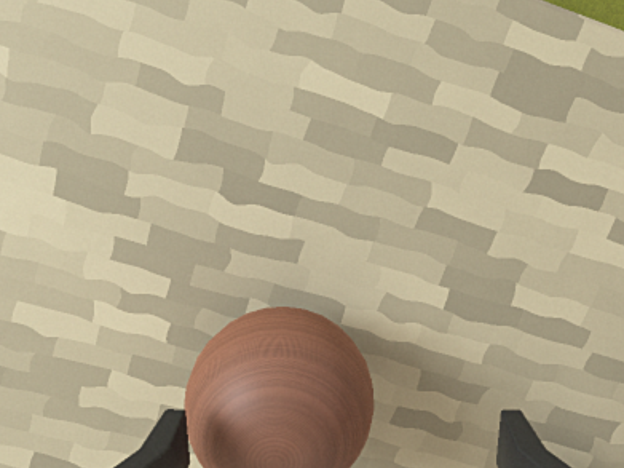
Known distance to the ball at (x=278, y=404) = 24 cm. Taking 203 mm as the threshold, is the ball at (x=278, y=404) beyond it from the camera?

yes

